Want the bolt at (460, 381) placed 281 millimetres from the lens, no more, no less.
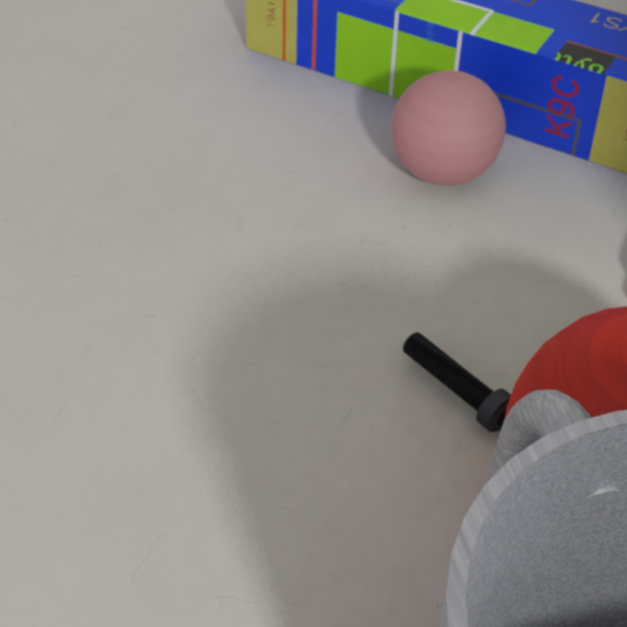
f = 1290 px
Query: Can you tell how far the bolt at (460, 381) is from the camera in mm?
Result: roughly 382 millimetres
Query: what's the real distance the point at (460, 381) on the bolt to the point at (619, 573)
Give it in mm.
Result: roughly 125 millimetres
